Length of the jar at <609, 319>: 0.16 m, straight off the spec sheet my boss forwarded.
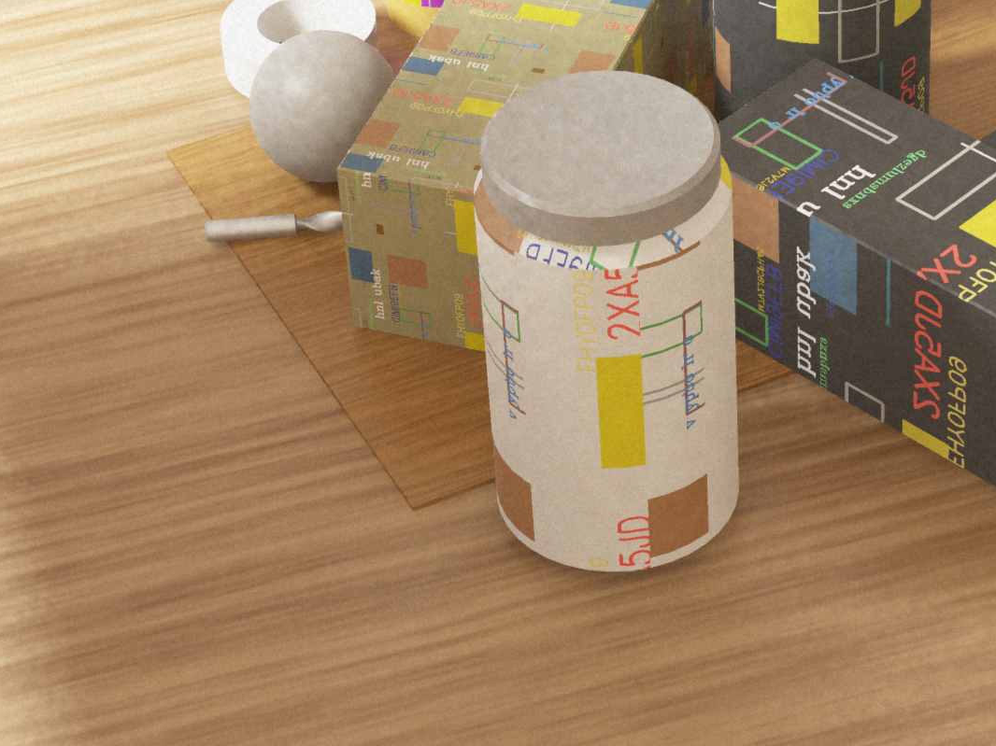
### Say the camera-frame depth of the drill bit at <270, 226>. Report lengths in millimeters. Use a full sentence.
The range from the camera to the drill bit at <270, 226> is 1344 millimetres.

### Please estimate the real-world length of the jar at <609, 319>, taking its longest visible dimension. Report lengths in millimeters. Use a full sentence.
The span of the jar at <609, 319> along its longest direction is 160 millimetres.

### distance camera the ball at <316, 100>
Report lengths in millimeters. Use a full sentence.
The distance from the camera to the ball at <316, 100> is 1334 millimetres.

